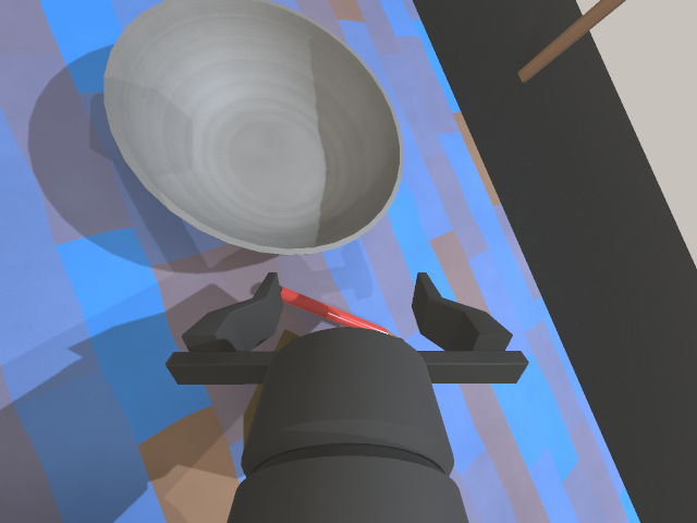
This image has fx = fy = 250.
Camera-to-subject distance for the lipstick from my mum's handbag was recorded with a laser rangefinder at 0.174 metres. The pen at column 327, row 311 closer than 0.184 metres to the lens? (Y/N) Y
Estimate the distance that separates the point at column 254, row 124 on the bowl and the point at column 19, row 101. 0.112 metres
